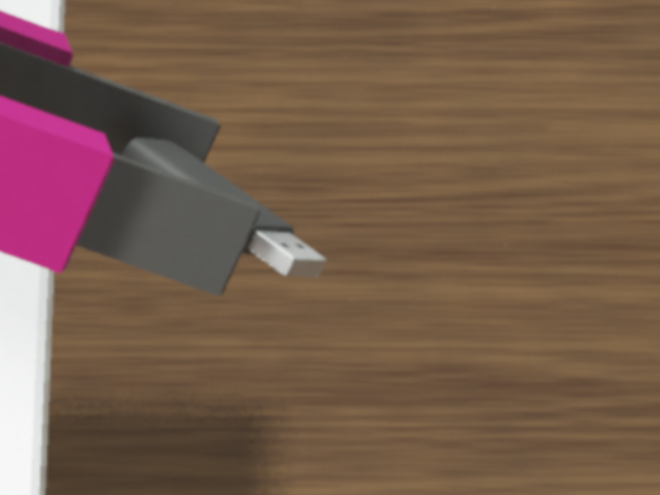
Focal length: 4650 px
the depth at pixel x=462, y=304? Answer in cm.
220.4 cm
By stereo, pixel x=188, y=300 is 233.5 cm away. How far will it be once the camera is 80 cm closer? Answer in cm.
153.5 cm
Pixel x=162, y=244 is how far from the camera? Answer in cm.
104.2 cm
